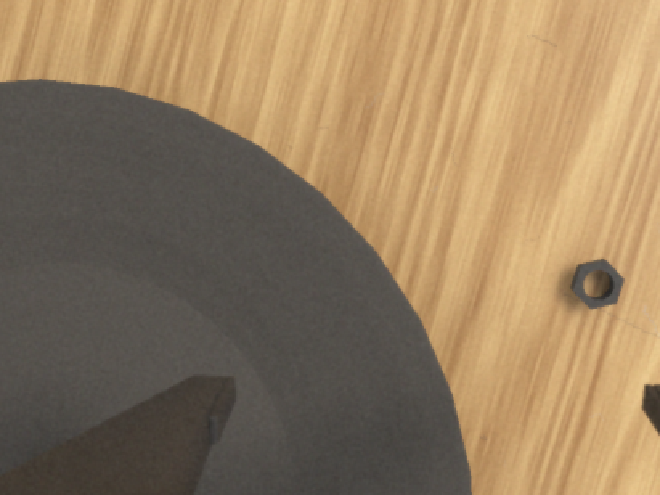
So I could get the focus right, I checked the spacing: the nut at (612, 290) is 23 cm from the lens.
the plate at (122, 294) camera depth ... 26 cm
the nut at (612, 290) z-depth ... 23 cm
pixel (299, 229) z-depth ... 23 cm
